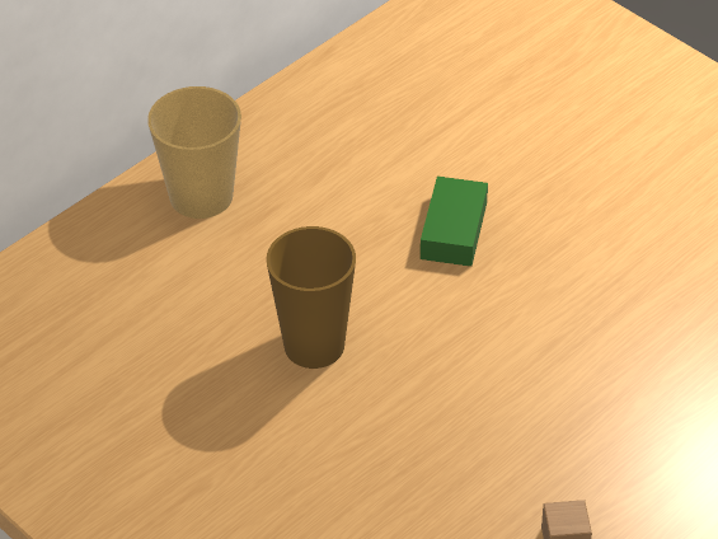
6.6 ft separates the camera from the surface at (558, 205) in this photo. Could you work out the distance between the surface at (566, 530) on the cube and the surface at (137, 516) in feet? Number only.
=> 1.1
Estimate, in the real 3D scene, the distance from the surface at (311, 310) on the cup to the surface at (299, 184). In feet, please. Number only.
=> 0.8
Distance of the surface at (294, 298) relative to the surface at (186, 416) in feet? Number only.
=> 0.5
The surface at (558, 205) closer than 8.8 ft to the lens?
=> Yes
